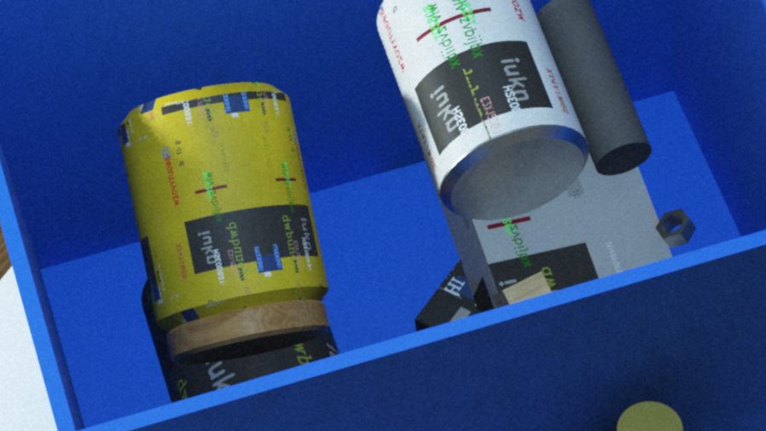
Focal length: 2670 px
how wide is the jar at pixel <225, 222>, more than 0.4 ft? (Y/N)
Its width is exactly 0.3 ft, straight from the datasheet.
N
